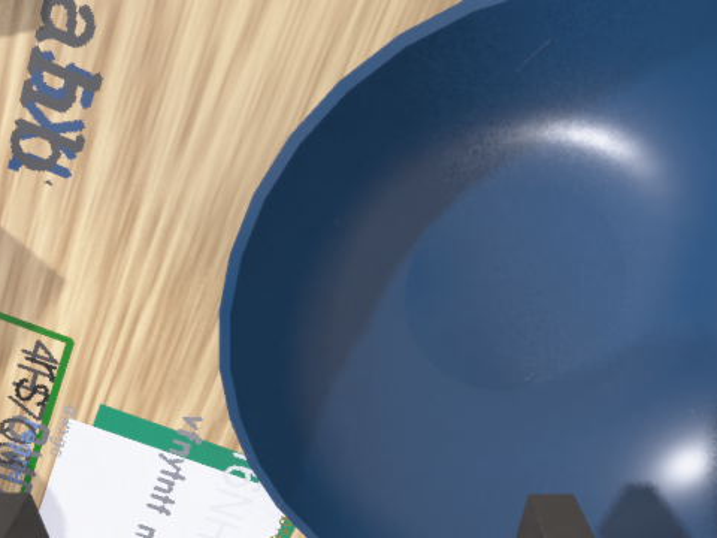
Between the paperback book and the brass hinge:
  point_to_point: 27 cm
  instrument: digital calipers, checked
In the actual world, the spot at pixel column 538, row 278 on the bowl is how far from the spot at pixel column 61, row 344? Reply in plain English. The distance from the spot at pixel column 538, row 278 on the bowl to the spot at pixel column 61, row 344 is 17 cm.
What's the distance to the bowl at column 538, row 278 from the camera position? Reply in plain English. The bowl at column 538, row 278 has a depth from the camera of 19 cm.
